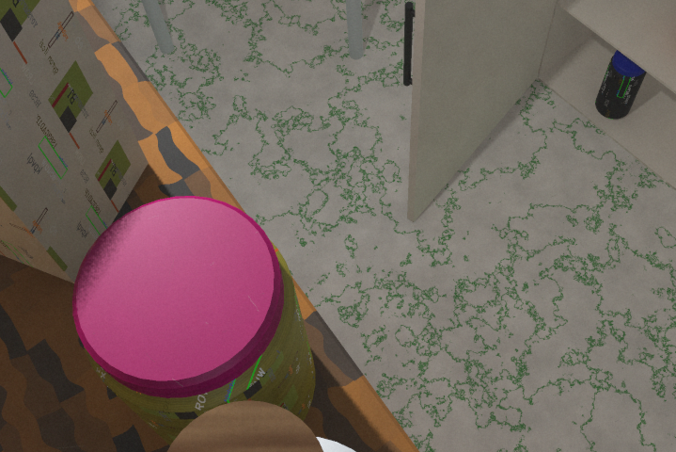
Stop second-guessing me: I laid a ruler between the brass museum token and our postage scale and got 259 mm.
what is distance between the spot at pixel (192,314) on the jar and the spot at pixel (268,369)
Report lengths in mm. around 33 mm
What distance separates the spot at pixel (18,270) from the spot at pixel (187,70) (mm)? around 1291 mm
